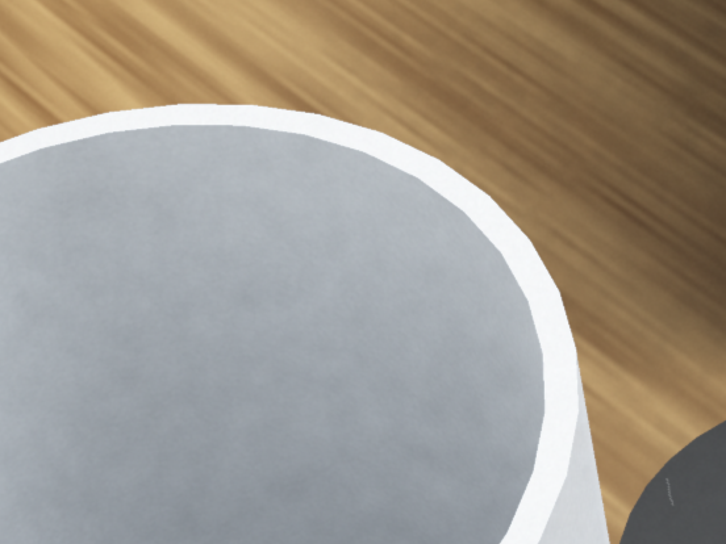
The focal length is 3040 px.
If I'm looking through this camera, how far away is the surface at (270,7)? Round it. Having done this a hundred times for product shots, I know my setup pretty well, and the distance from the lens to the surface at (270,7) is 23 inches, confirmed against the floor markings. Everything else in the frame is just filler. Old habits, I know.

23 inches

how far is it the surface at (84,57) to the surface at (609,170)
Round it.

4 inches

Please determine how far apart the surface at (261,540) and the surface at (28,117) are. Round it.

6 inches

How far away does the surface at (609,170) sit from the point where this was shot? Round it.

21 inches

